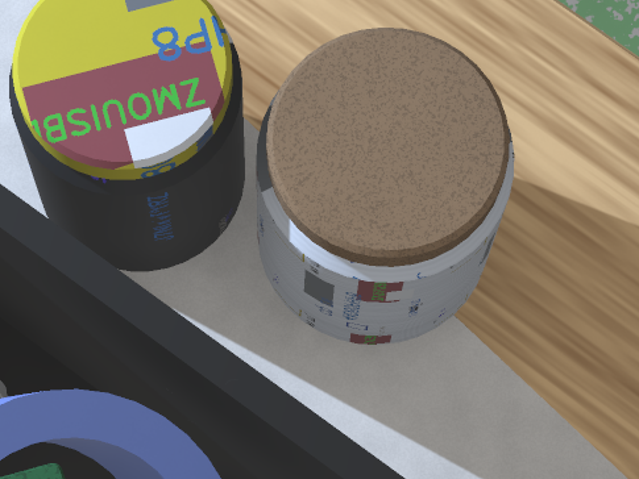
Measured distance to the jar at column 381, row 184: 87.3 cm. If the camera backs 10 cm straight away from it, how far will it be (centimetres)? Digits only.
97.3
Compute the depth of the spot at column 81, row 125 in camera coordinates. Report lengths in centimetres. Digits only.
86.9
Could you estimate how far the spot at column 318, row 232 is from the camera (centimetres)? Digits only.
86.8
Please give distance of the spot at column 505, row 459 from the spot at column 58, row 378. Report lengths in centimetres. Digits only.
20.4
